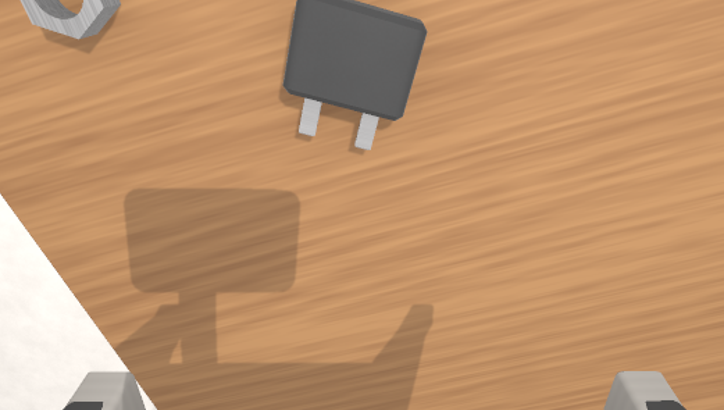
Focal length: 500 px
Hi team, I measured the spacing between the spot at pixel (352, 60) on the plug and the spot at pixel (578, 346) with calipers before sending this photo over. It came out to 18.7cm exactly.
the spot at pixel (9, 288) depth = 102.8cm
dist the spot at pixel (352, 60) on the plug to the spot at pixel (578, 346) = 18.7cm
